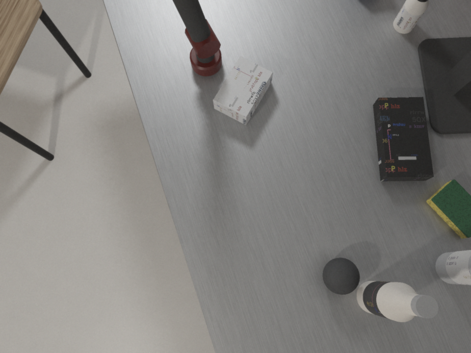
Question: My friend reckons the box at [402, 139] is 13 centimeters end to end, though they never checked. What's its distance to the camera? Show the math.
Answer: True size ≈ 17.3 cm
Edge pixels: (398, 97), (407, 180)
Size in pixels = sqrt((407 - 398)^2 + (180 - 97)^2) = 83 px
Focal length ≈ 400 px
Depth = focal length * true size / size in pixels = 400 * 17.3 / 83 = 83.4 cm
